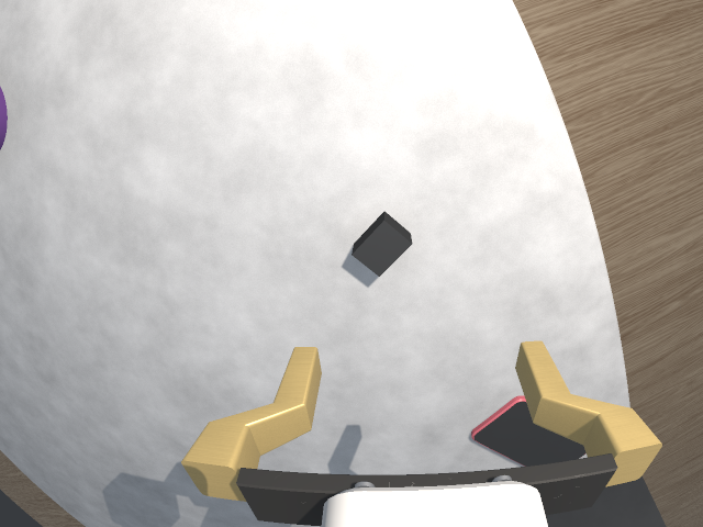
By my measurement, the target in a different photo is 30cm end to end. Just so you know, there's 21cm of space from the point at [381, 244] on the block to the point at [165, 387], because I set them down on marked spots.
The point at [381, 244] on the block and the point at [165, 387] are 21cm apart.
